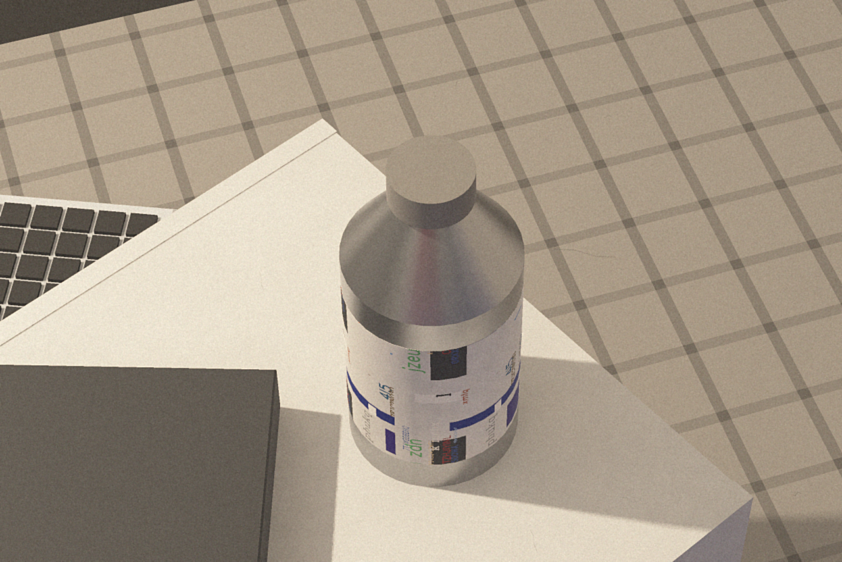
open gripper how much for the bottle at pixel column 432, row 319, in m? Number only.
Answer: 0.063
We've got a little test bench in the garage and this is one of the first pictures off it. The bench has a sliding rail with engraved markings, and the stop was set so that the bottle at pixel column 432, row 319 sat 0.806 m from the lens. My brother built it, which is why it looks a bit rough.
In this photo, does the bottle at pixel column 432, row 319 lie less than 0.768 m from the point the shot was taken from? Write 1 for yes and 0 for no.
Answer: 0
